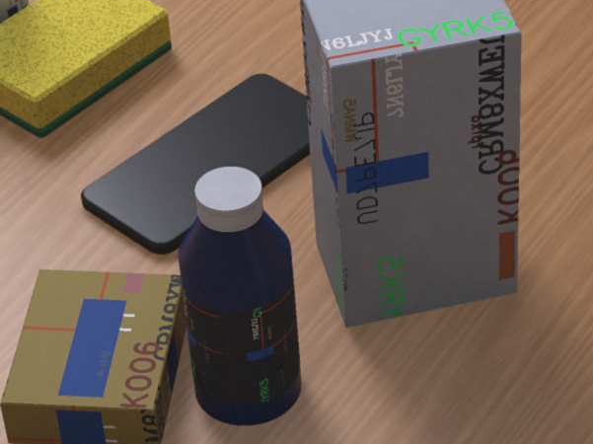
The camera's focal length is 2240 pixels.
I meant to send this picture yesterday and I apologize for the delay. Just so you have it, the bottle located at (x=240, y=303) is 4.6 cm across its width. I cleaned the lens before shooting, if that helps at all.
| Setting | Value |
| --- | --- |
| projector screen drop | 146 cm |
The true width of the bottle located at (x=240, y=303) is 4.6 cm.
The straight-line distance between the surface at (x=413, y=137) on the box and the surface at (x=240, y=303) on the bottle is 10.3 cm.
